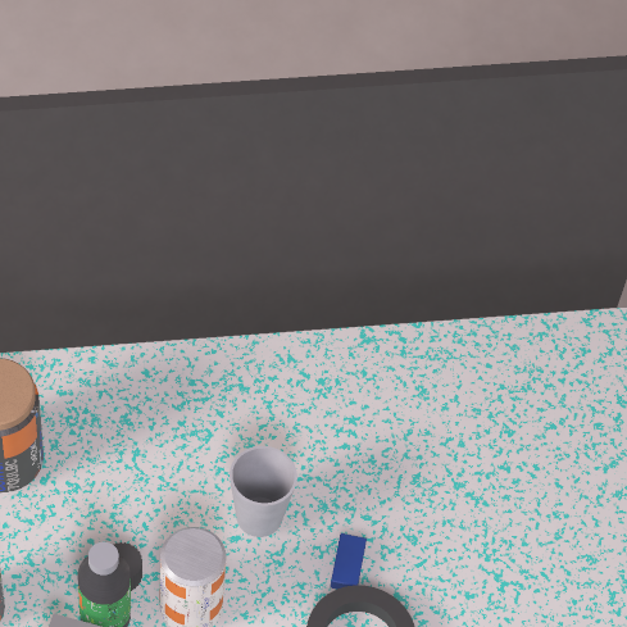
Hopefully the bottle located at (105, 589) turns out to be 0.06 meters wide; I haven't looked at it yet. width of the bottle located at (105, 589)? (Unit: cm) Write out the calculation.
Depth: about 210.6 cm
Endpoints: (78, 590), (130, 590)
Span in pixels = 130 - 78 = 52 px
Focal length: about 2110 px
True span = depth * span in pixels / focal length = 210.6 * 52 / 2110 = 5.2 cm
